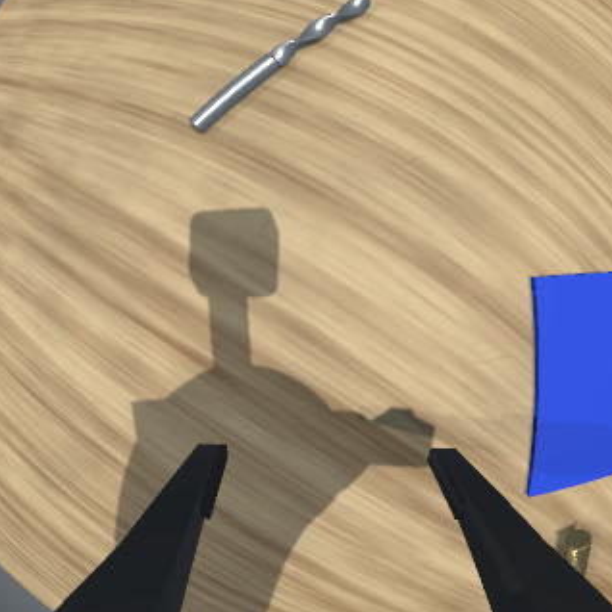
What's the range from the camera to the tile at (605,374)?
125 millimeters
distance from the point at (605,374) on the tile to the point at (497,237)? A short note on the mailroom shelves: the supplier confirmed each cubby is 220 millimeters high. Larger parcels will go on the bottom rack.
81 millimeters
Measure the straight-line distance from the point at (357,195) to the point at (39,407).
201 millimeters
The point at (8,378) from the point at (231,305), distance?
157 millimeters
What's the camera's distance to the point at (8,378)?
168 millimeters
